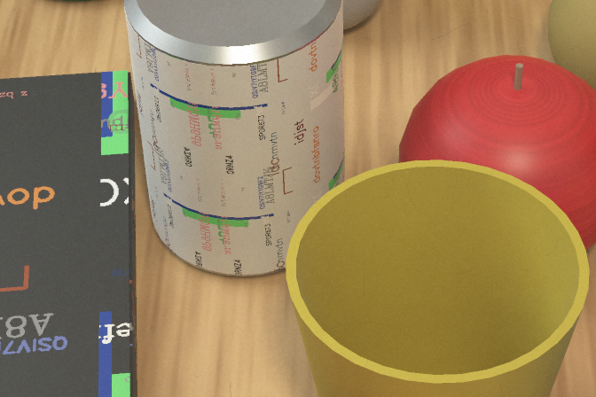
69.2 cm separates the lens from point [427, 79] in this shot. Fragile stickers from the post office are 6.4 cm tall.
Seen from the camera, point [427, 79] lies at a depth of 69.2 cm.
